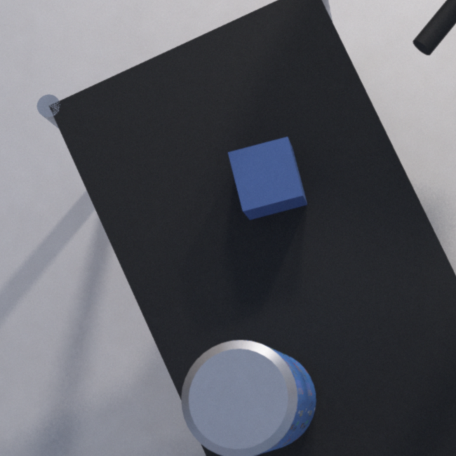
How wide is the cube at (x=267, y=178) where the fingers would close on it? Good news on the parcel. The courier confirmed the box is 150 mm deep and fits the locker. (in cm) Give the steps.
Distance ≈ 72.9 cm
Opposite edges: (236, 186), (298, 170)
Size in the image = √((298 - 236)² + (186 - 170)²) = 64 px
Focal length ≈ 1350 px
Actual size = distance · size in the image / focal length = 72.9 · 64 / 1350 = 3.5 cm
